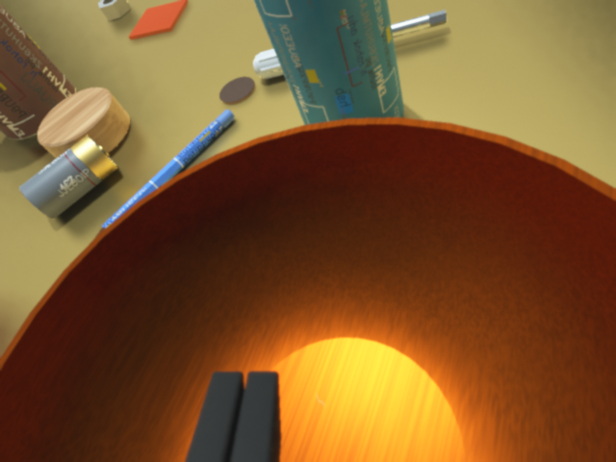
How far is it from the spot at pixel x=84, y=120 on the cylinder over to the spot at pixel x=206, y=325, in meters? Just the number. 0.189
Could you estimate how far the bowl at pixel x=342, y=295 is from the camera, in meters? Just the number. 0.169
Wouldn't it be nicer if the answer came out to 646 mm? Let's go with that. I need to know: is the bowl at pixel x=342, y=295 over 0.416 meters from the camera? no
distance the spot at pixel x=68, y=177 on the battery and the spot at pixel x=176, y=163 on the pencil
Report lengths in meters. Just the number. 0.065
